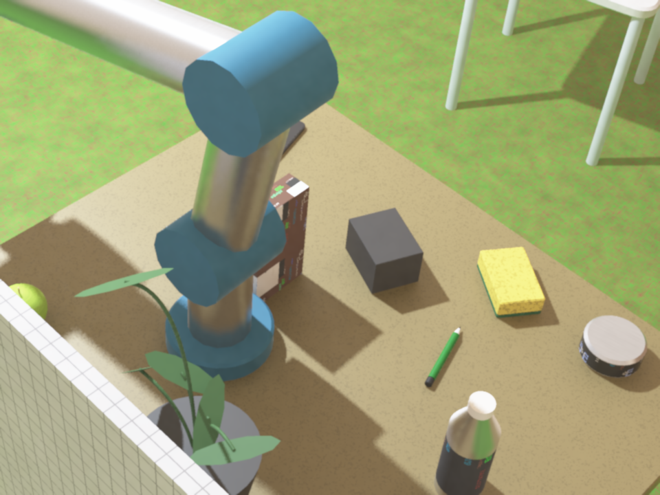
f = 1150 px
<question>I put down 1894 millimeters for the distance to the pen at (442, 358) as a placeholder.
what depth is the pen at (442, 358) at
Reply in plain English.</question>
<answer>The camera is 1517 millimeters from the pen at (442, 358).</answer>
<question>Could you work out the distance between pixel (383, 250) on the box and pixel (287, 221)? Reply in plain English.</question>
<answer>My estimate is 154 millimeters.</answer>
